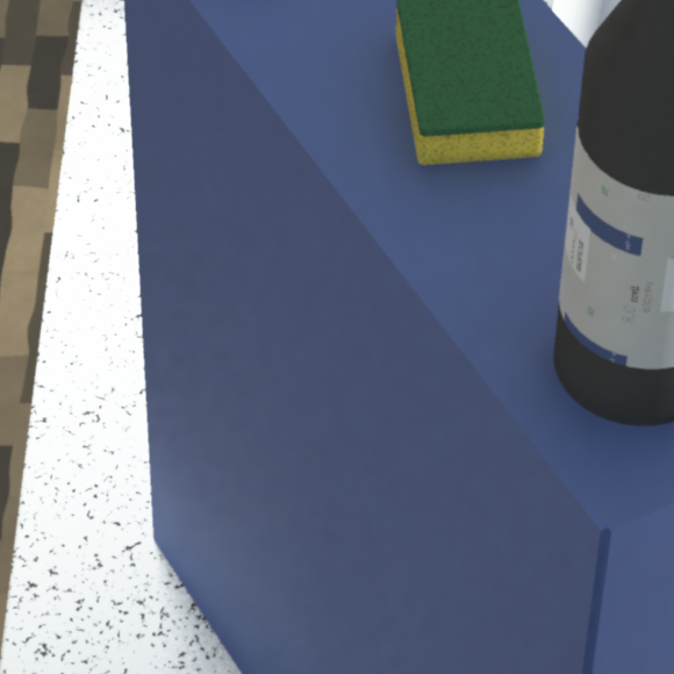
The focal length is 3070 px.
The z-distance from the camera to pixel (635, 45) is 1.2 metres.
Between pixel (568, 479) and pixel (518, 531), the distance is 0.08 metres.
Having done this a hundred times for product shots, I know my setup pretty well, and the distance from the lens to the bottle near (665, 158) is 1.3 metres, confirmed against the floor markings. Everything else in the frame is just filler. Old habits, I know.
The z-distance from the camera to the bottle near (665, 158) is 1.3 metres.
